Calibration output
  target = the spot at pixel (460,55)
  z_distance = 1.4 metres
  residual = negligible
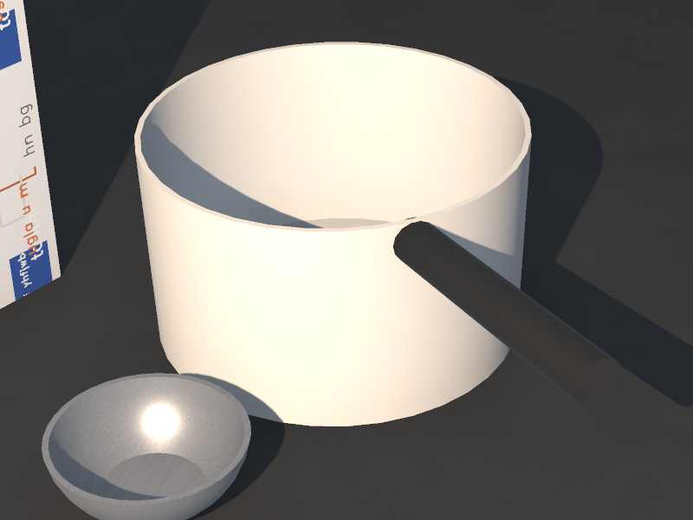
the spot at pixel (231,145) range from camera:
1.12 metres
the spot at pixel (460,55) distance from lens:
1.4 metres
